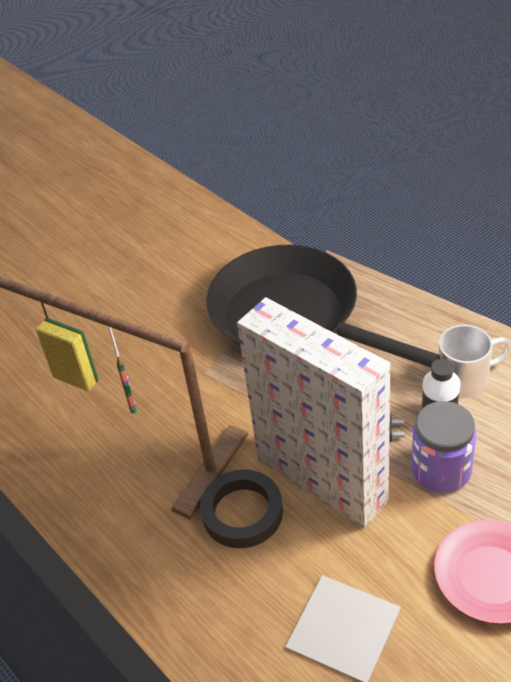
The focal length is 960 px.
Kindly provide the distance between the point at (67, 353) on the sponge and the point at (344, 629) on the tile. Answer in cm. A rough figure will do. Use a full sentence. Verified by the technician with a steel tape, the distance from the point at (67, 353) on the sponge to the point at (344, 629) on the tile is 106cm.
The Euclidean distance from the point at (67, 353) on the sponge to the point at (344, 629) on the tile measures 106cm.
